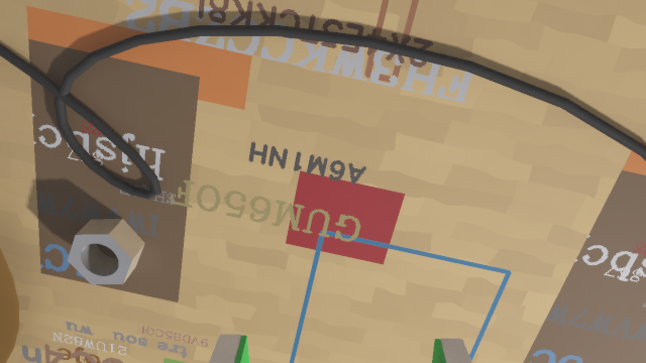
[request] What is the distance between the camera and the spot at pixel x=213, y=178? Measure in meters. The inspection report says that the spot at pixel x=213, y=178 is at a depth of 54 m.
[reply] 54 m can't be right. It looks like about 0.261 m.
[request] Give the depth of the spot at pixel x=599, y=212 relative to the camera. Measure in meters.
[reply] Approximately 0.252 m.
